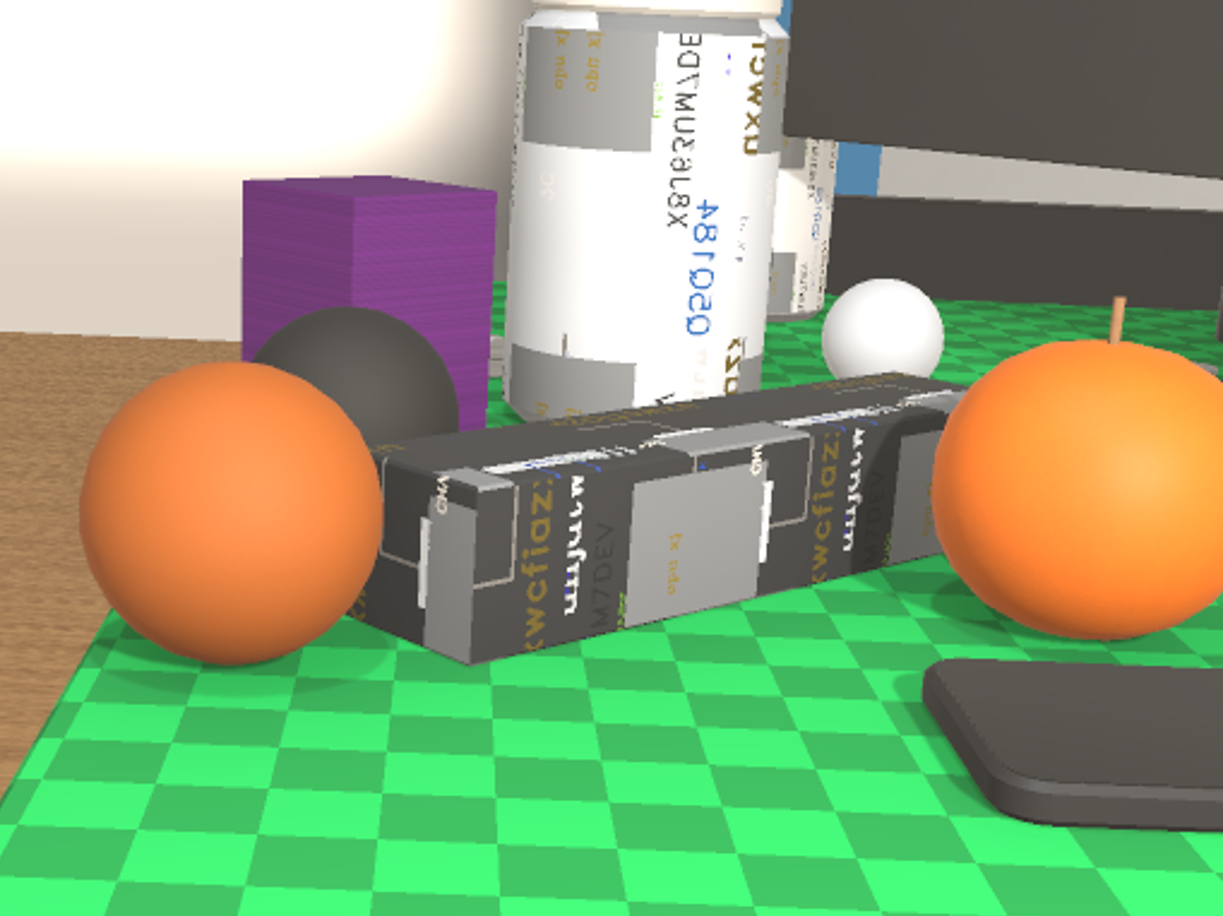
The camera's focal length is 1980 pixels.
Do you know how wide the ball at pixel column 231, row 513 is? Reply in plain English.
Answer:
roughly 0.059 m
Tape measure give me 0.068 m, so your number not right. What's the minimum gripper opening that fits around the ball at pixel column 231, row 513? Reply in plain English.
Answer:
0.068 m wide.
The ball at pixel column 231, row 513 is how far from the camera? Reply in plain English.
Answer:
0.428 m.
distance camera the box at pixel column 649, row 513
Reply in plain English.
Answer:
That's 0.501 m.
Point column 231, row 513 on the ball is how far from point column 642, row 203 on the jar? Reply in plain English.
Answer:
I get 0.313 m.
